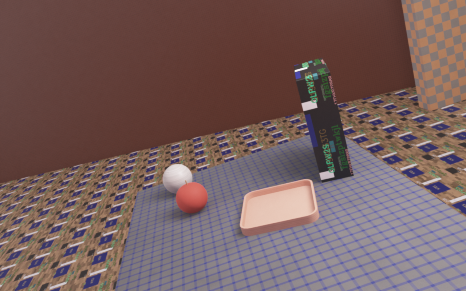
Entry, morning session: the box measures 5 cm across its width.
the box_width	5 cm.
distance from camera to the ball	78 cm.
